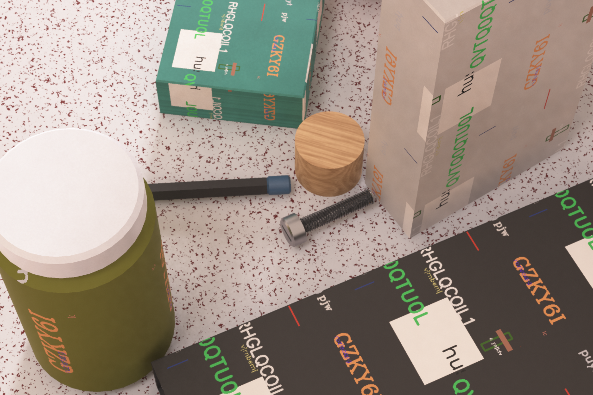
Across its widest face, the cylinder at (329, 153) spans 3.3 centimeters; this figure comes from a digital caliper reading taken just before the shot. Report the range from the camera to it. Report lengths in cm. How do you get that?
Actual size = 3.3 cm (given)
Opposite edges: (294, 154), (363, 154)
Size in pixels = 363 − 294 = 69 px
Focal length ≈ 1240 px
Depth = focal length × actual size / size in pixels = 1240 × 3.3 / 69 = 59.3 cm
